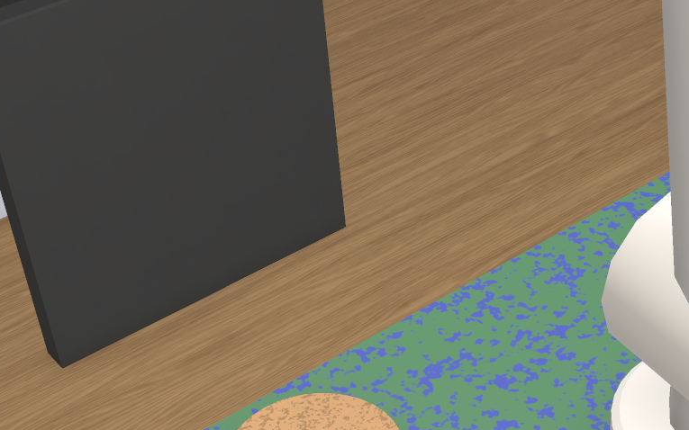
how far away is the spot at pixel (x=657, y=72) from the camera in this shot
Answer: About 2.846 meters
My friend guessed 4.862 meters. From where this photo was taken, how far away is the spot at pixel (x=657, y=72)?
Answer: About 2.846 meters
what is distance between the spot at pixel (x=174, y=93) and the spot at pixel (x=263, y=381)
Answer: About 0.508 meters
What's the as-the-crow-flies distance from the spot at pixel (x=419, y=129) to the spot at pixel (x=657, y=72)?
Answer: About 0.586 meters
